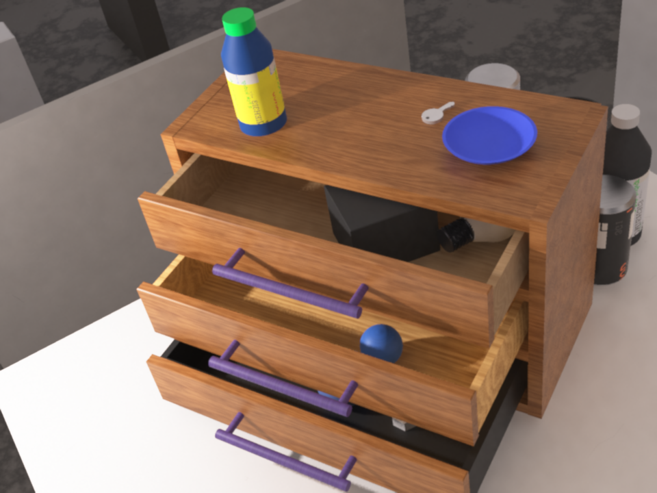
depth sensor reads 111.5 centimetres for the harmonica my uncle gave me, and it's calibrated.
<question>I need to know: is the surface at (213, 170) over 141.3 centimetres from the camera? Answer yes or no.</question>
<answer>no</answer>
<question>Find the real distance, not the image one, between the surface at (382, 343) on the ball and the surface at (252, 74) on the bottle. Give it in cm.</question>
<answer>28.6</answer>
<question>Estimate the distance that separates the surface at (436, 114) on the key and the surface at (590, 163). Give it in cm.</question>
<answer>15.5</answer>
